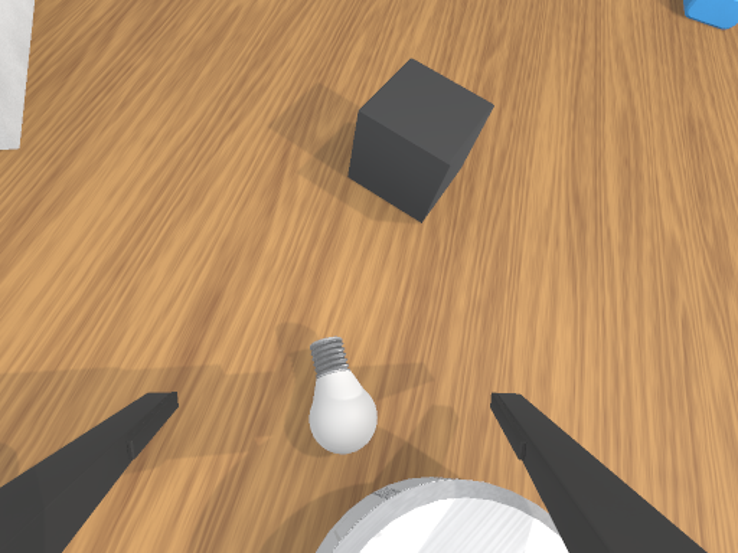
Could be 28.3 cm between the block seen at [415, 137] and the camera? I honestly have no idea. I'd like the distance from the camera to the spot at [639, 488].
Close to 14.5 cm.

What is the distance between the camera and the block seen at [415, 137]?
It's roughly 14.7 cm from the lens.

